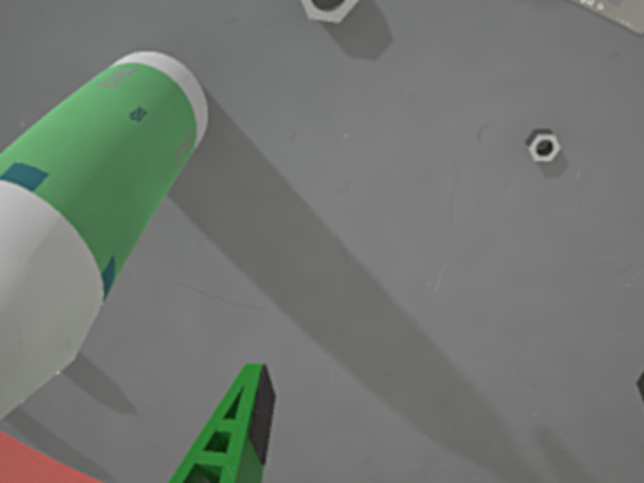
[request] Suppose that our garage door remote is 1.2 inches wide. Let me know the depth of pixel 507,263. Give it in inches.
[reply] 9.3
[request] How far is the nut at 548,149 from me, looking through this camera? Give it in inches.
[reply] 7.5
